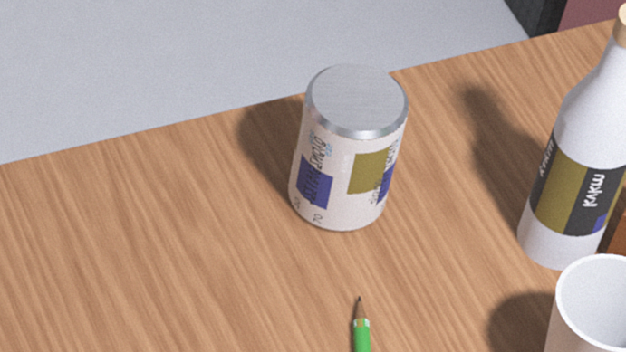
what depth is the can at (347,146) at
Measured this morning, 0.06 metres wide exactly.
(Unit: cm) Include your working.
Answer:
True size ≈ 6.0 cm, as given
Edge pixels: (298, 135), (395, 159)
Apparent size = √((395 − 298)² + (159 − 135)²) = 100 px
Focal length ≈ 1770 px
Depth = focal length × true size ÷ apparent size = 1770 × 6.0 ÷ 100 = 106.2 cm
